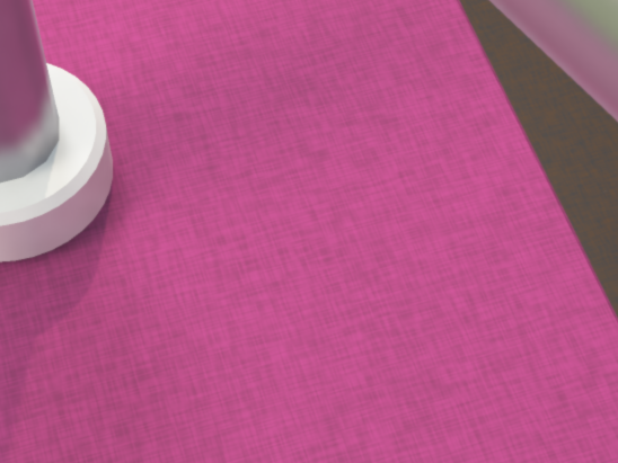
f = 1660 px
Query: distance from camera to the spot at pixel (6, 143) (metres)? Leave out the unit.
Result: 0.704
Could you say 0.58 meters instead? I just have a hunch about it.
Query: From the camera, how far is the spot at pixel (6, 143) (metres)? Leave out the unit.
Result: 0.704
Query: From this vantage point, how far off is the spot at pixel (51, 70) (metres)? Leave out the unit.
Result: 0.76
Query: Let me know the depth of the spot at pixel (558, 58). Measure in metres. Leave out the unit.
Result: 0.282
